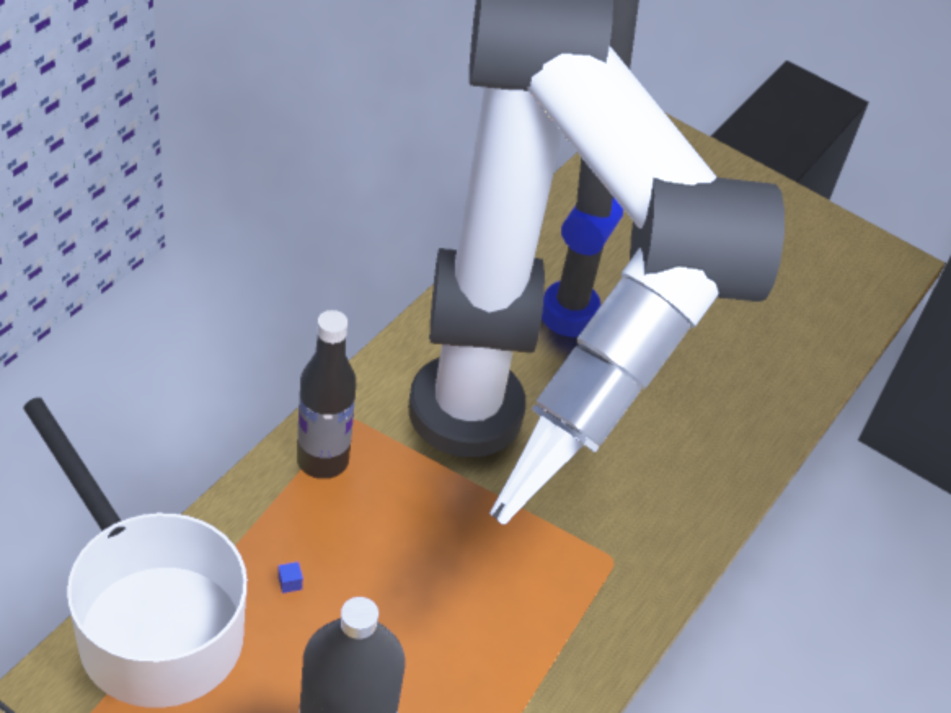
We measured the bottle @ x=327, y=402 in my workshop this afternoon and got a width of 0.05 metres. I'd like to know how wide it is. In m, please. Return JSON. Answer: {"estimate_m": 0.05}
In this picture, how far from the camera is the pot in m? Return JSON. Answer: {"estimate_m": 1.38}
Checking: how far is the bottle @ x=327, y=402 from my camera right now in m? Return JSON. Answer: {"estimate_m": 1.41}
